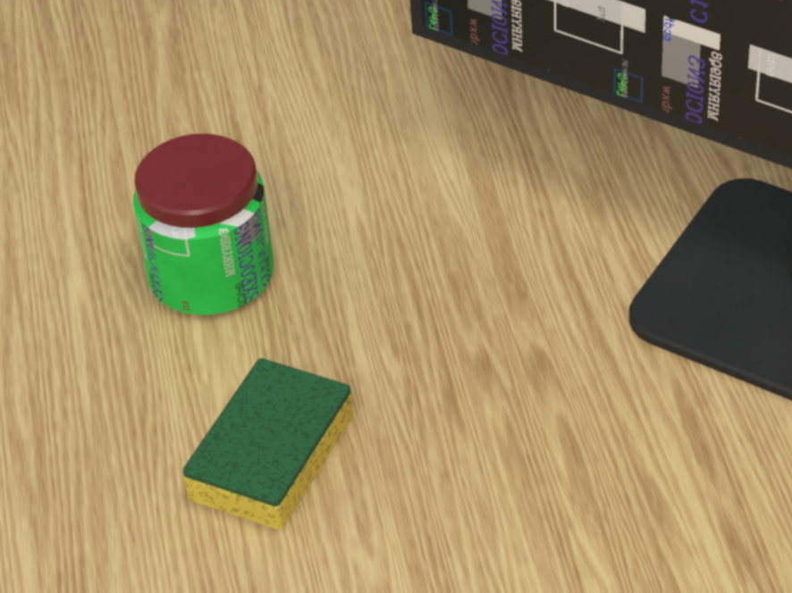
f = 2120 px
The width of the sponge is 0.07 metres.
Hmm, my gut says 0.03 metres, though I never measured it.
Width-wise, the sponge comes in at 0.07 metres.
